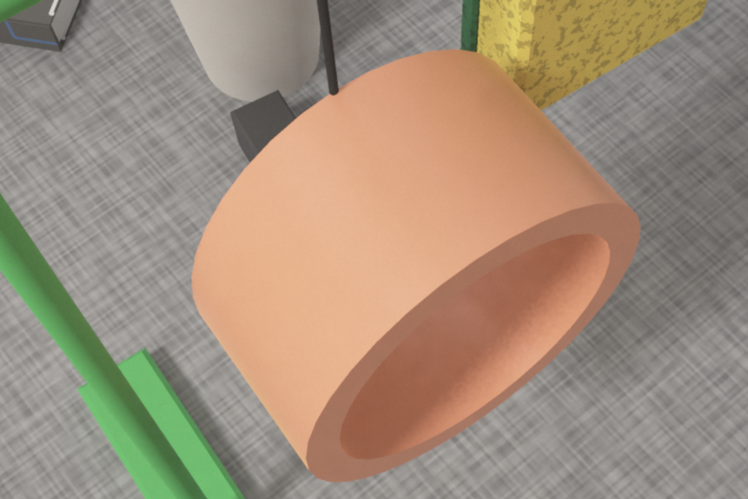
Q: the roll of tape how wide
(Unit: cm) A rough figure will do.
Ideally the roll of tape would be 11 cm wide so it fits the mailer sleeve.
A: For the roll of tape, the width is 9 cm.
